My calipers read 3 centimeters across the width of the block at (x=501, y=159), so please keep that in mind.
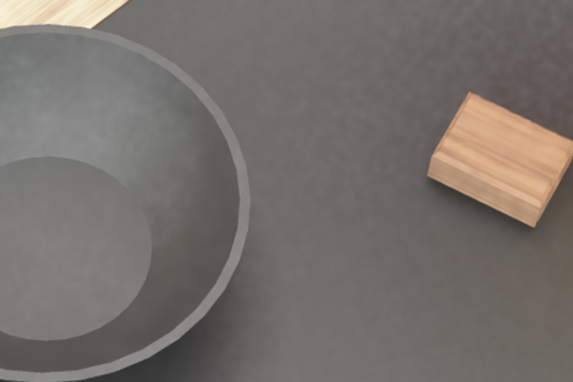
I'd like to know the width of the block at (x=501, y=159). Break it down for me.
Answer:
Physical size ≈ 3.0 cm (given)
No estimate is needed, so the answer is 3.0 cm.
